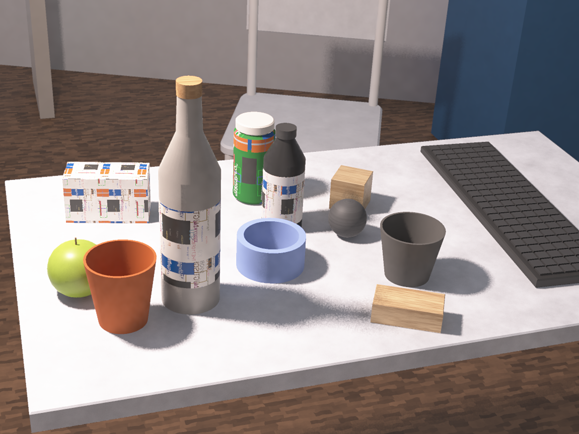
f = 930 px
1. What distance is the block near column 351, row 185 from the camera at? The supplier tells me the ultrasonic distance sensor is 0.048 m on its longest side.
About 1.407 m
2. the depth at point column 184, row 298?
About 1.168 m
